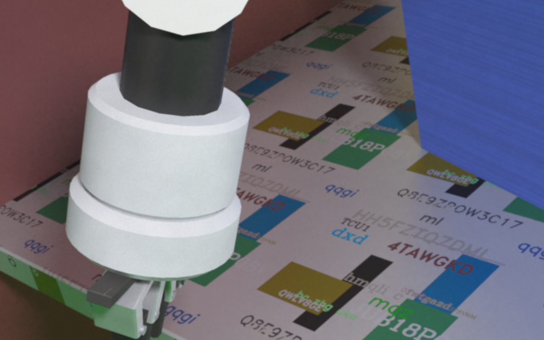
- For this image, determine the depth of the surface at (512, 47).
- Roughly 684 mm.
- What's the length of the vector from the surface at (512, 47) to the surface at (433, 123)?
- I get 137 mm.
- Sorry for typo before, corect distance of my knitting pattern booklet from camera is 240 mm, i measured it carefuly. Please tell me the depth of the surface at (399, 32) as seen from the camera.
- It's roughly 1060 mm from the lens.
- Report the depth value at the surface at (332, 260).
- Approximately 727 mm.
